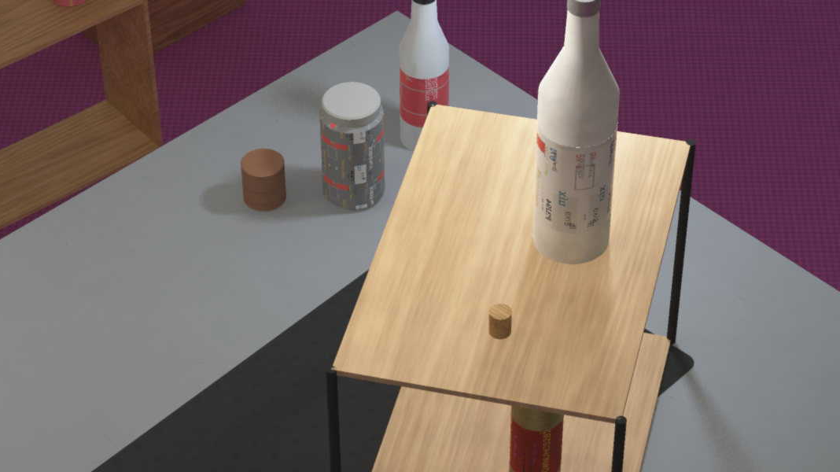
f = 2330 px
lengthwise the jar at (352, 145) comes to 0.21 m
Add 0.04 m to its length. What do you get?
0.25 m

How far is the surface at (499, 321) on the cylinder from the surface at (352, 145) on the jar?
0.78 m

